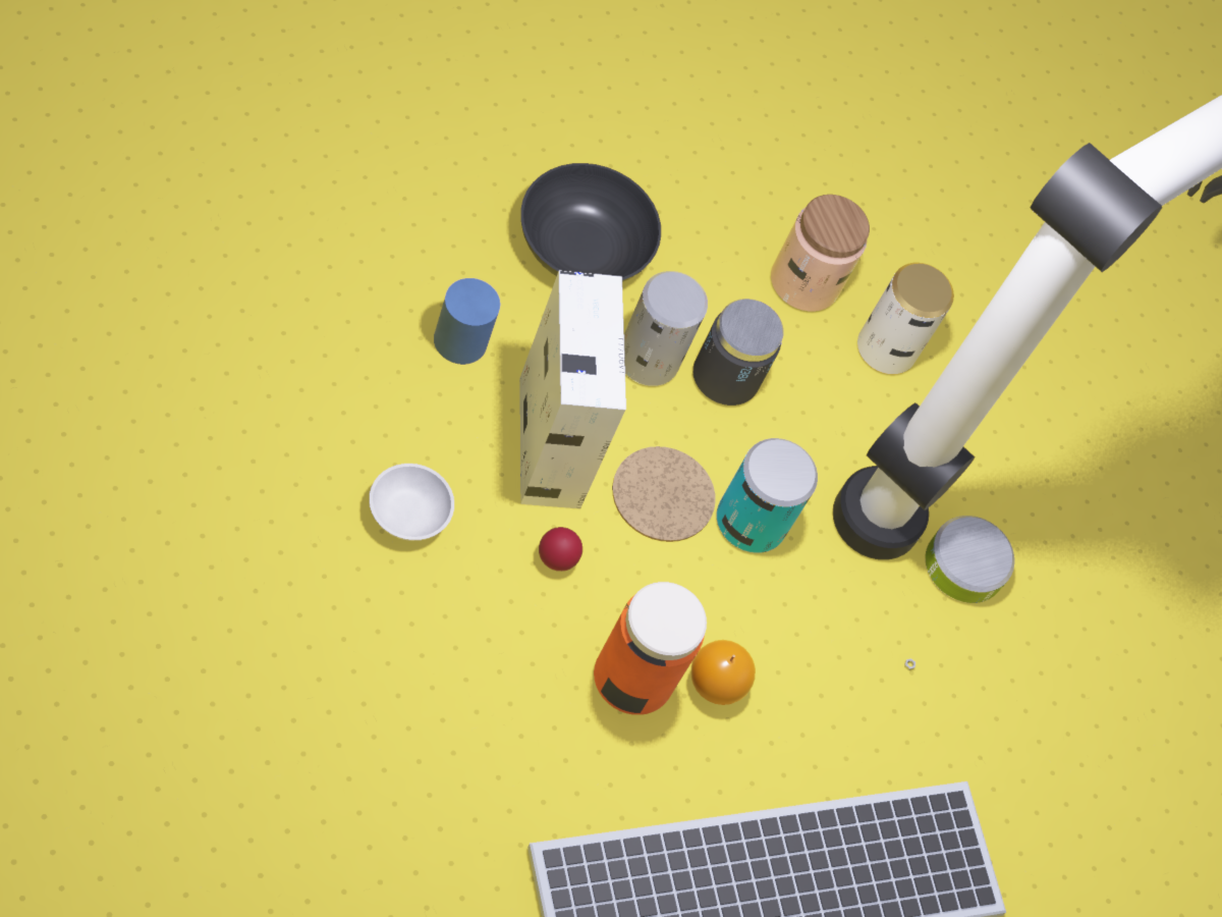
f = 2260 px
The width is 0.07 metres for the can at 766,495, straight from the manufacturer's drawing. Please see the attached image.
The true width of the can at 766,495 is 0.07 metres.
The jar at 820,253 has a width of 0.07 metres.
